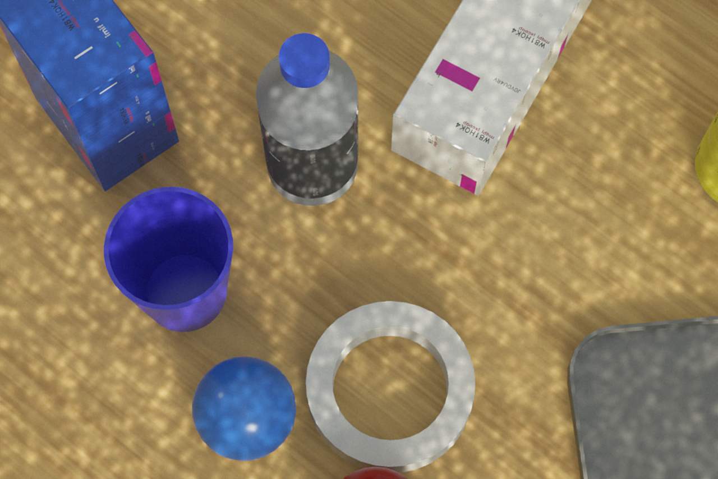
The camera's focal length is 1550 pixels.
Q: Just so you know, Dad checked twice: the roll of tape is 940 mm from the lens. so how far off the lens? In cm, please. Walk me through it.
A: Distance from the camera ≈ 94.0 cm (from the question)
No estimate is needed, so the answer is 94.0 cm.
